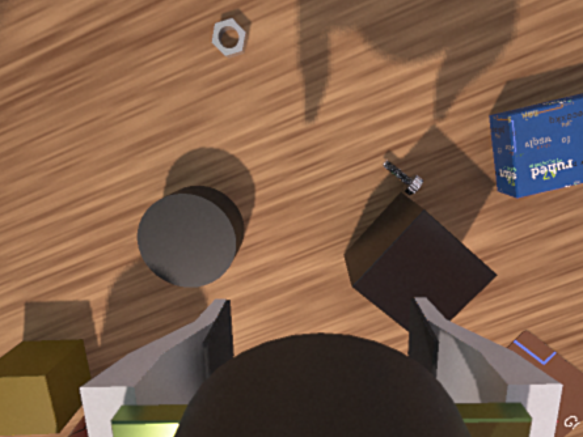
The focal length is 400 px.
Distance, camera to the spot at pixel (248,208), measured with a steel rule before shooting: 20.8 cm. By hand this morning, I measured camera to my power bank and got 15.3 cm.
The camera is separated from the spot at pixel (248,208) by 20.8 cm.
